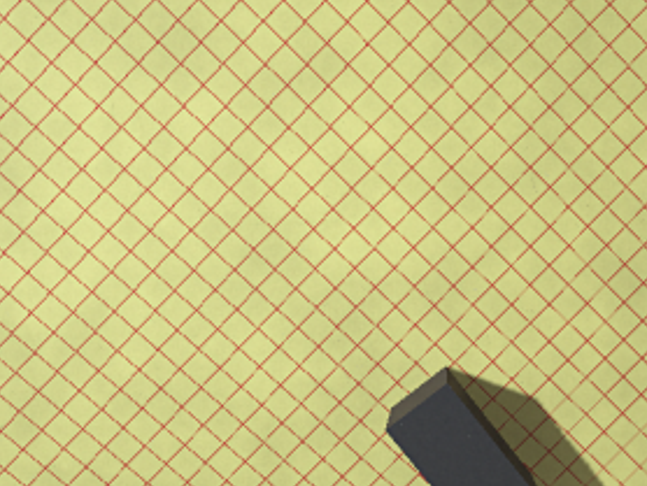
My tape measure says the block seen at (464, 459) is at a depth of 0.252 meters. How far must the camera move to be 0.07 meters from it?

That comes to 0.182 meters.

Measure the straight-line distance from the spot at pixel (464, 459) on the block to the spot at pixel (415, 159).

0.139 meters

